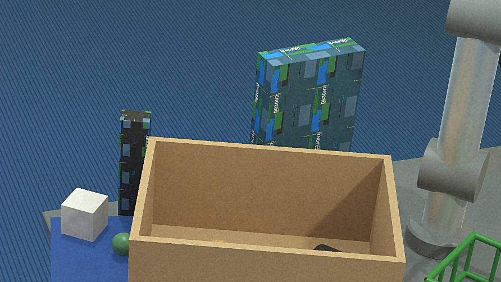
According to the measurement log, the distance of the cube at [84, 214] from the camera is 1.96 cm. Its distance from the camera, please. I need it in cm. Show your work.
1.96 cm can't be right, so I'll go by the picture.
Actual size ≈ 8.6 cm
Opposite edges: (61, 208), (107, 221)
Apparent size = sqrt((107 - 61)^2 + (221 - 208)^2) = 48 px
Focal length ≈ 1160 px
Depth = focal length * actual size / apparent size = 1160 * 8.6 / 48 = 207.8 cm
